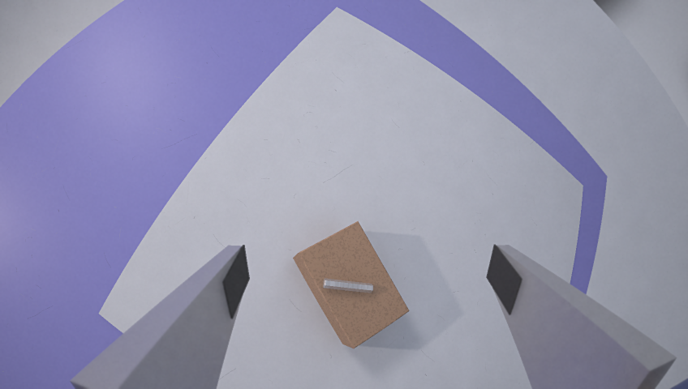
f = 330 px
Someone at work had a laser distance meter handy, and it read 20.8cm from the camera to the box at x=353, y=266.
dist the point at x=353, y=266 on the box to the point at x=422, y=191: 10cm
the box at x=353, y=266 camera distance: 20.8cm
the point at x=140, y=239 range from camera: 20cm
